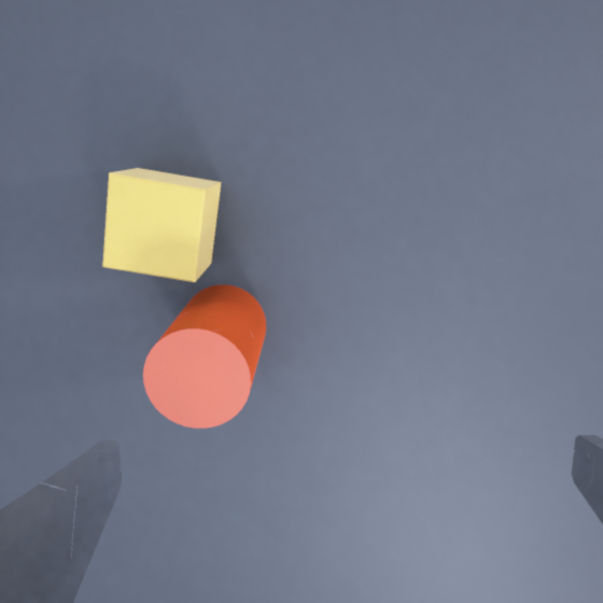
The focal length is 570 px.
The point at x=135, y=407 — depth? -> 11 inches
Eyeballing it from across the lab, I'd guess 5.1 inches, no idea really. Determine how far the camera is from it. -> 11 inches
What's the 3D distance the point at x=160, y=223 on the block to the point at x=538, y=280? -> 6.5 inches
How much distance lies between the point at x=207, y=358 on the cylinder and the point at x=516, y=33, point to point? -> 7 inches
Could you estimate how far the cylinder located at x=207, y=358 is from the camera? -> 8 inches
